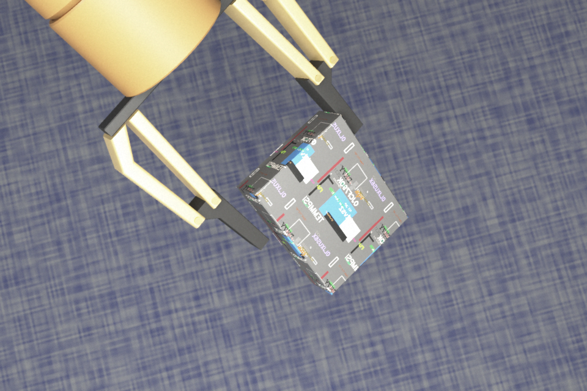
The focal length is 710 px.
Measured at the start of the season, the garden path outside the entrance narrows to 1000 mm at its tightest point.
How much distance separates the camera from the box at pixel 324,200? 438 mm
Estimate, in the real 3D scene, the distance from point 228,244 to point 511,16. 404 mm
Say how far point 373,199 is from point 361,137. 322 mm
